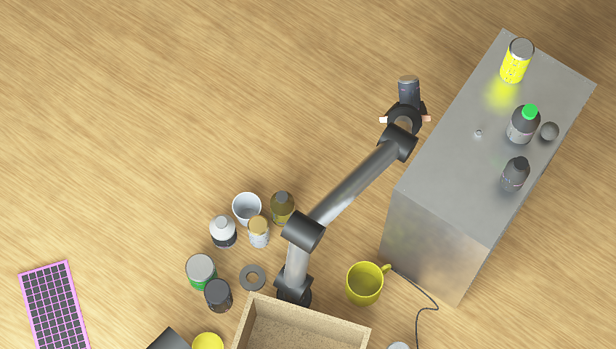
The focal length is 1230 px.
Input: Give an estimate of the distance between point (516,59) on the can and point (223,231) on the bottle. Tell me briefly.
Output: 3 ft
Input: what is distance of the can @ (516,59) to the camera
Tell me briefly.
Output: It's roughly 8.3 ft from the lens.
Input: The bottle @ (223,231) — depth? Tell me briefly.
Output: 10 ft.
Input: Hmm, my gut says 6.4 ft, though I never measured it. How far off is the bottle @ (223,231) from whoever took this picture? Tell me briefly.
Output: 10 ft, roughly.
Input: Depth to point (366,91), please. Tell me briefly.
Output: That's 10.8 ft.
